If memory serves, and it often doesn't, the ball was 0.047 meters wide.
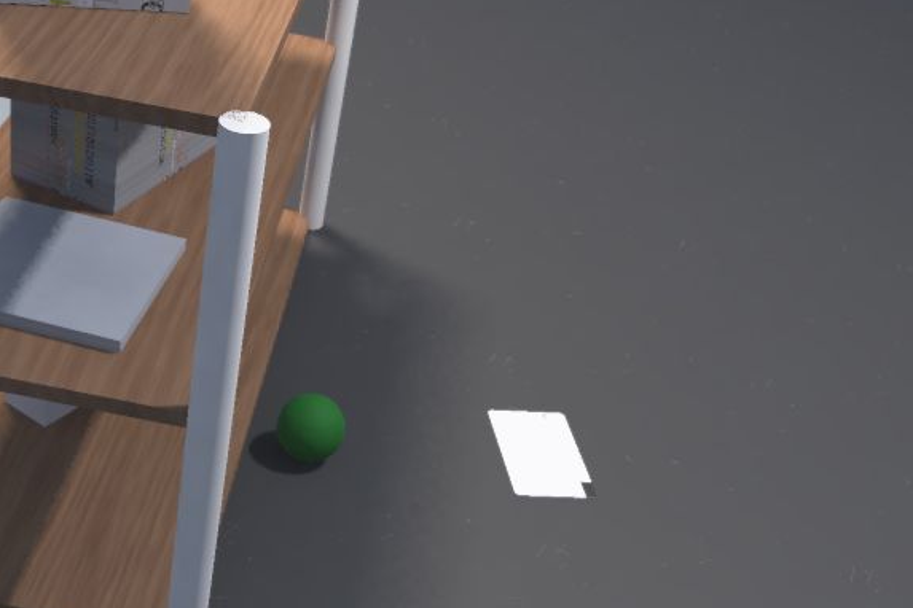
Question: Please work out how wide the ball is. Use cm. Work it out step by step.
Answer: Distance ~ 81.3 cm
Edge pixels: (278, 427), (344, 427)
Span in the image = 344 - 278 = 66 px
Focal length ~ 1320 px
True span = distance * span in the image / focal length = 81.3 * 66 / 1320 = 4.1 cm
